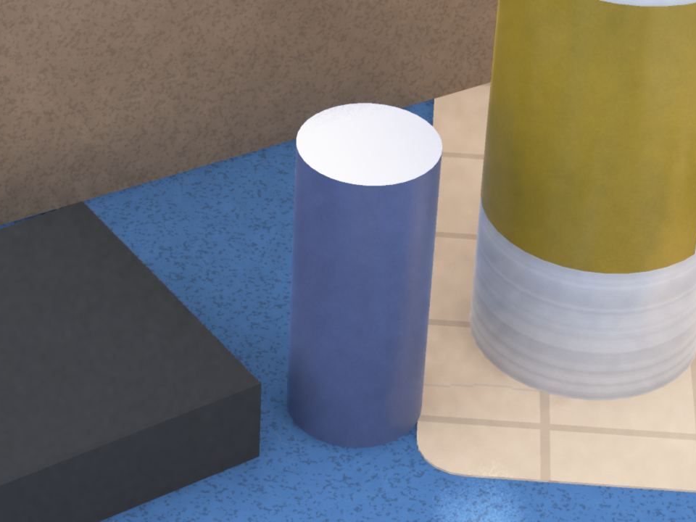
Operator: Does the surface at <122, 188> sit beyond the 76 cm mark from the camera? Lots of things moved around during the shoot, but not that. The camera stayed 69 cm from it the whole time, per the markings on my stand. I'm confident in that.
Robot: Nope.
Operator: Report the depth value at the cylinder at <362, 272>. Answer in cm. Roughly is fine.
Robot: 58 cm.
